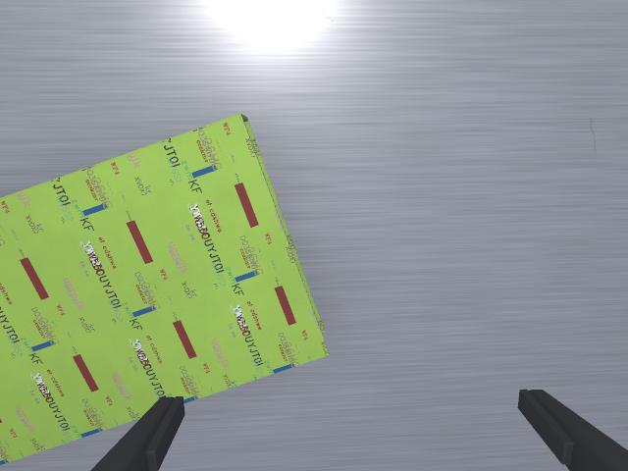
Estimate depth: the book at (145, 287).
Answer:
Roughly 19.3 centimetres from the viewpoint.
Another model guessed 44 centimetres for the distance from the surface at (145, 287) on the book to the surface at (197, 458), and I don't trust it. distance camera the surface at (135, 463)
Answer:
8.9 centimetres from the camera.
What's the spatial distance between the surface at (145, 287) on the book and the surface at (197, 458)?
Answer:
I'd say 12.8 centimetres.
